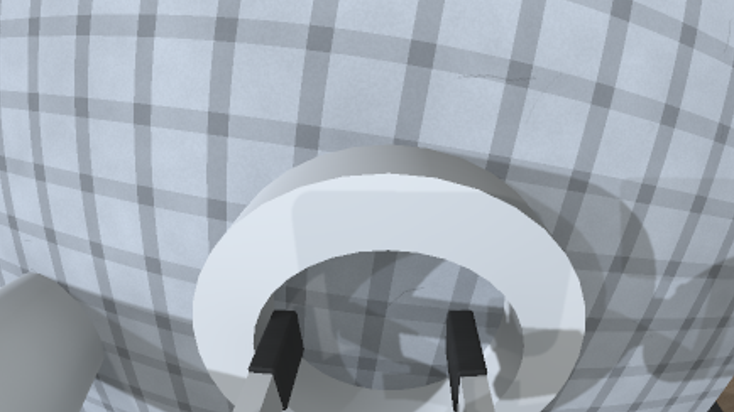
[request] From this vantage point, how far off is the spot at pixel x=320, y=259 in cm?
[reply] Roughly 9.4 cm
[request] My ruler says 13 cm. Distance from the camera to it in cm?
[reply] 13 cm
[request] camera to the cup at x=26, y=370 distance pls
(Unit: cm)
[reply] Roughly 13.8 cm
